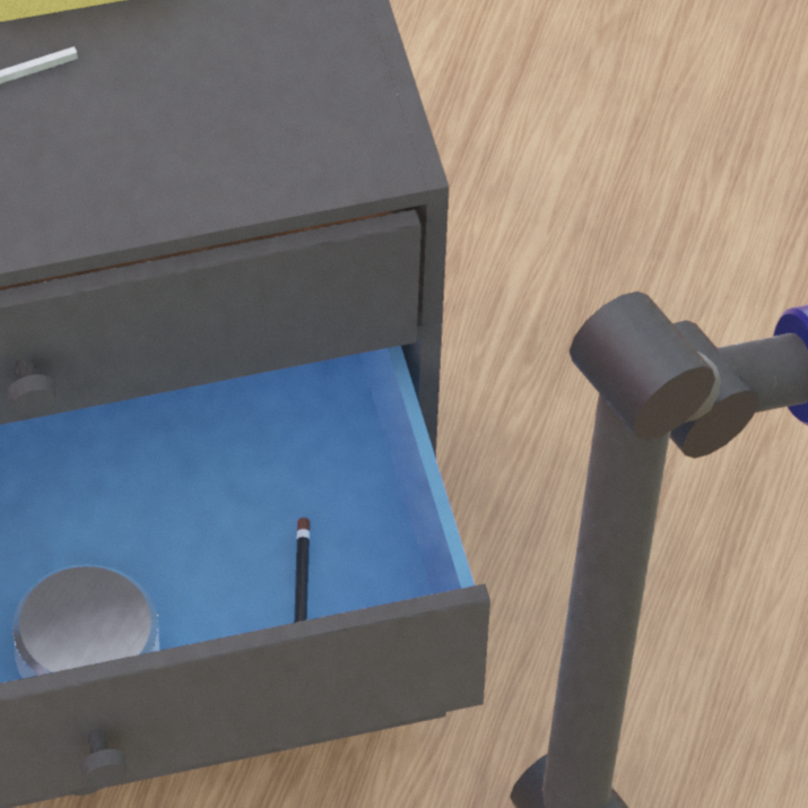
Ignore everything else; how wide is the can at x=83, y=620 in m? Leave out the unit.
0.08
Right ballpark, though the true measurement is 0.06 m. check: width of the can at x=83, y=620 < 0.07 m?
yes
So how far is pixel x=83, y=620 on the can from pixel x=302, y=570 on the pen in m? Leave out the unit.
0.1
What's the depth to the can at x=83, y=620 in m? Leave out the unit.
2.13
